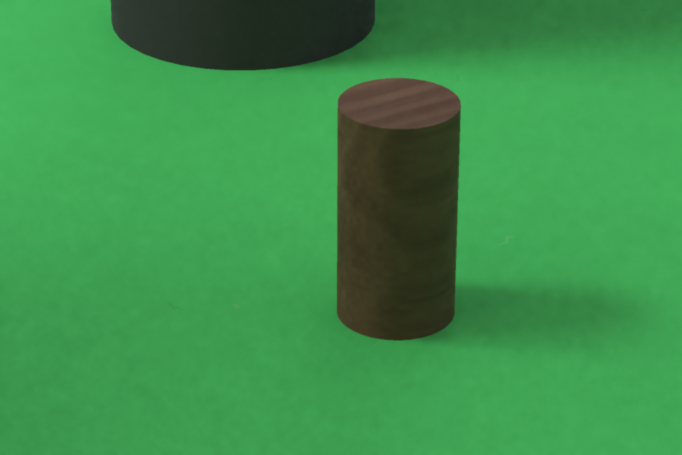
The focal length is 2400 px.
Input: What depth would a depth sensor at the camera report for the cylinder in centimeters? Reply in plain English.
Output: It's 59.5 centimeters away.
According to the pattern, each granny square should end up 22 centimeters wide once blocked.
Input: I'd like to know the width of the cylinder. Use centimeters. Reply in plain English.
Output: I'd estimate 3 centimeters.
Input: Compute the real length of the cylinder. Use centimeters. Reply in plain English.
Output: 6.7 centimeters end to end.
